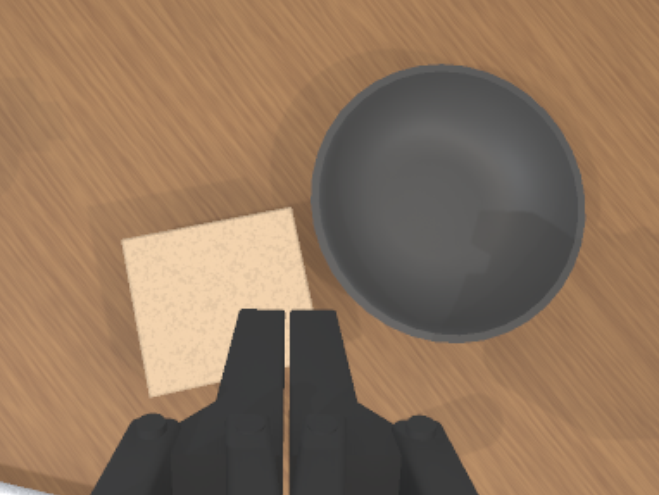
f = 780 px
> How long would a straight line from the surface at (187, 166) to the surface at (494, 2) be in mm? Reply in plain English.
The surface at (187, 166) and the surface at (494, 2) are 151 millimetres apart.
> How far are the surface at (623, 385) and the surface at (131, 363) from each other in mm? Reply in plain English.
The distance from the surface at (623, 385) to the surface at (131, 363) is 198 millimetres.
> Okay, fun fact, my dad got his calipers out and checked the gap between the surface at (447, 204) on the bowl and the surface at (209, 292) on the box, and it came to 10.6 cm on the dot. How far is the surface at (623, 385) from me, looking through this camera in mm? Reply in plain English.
The z-distance from the camera to the surface at (623, 385) is 324 millimetres.
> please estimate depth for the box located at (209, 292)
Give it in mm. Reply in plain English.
Relative to the camera, the box located at (209, 292) sits at a depth of 271 millimetres.
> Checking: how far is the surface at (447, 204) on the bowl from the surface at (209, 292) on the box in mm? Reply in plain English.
Straight-line distance, the surface at (447, 204) on the bowl to the surface at (209, 292) on the box: 106 millimetres.
